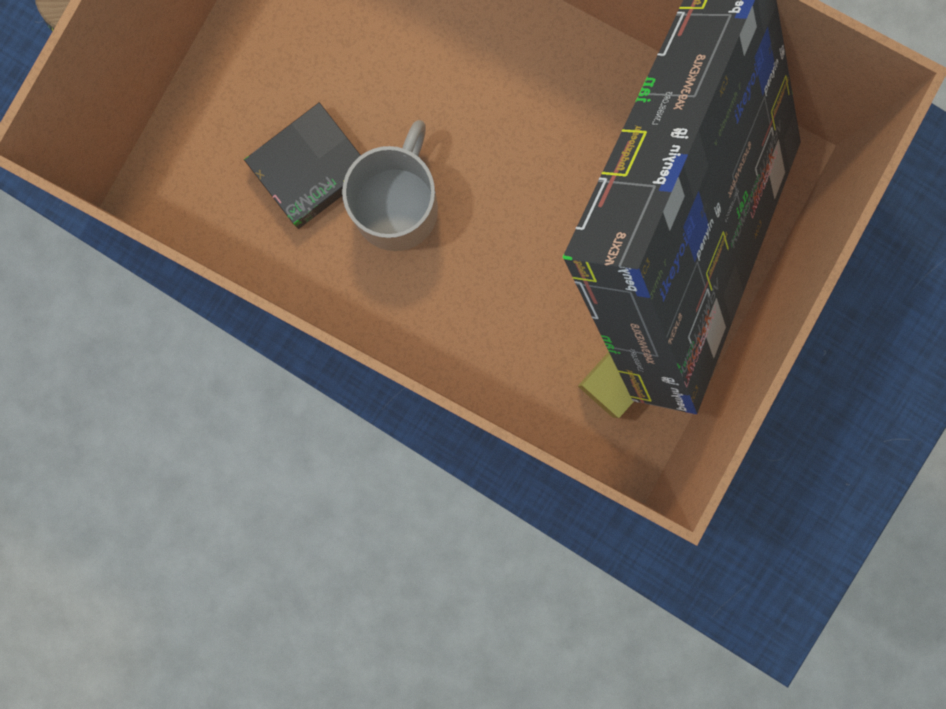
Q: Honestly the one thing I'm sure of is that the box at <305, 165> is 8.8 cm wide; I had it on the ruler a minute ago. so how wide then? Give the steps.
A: Real size ≈ 8.8 cm (from the question)
So the width is 8.8 cm.
